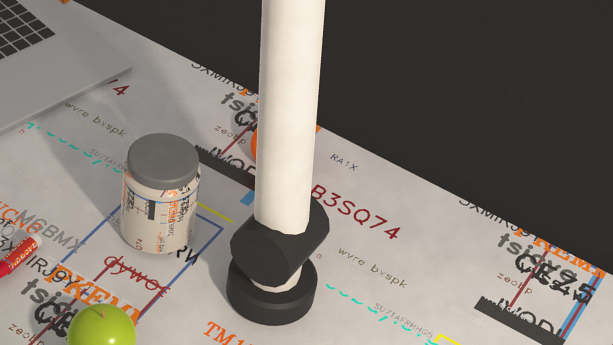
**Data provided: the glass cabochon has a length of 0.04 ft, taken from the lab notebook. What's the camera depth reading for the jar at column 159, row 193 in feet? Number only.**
4.7

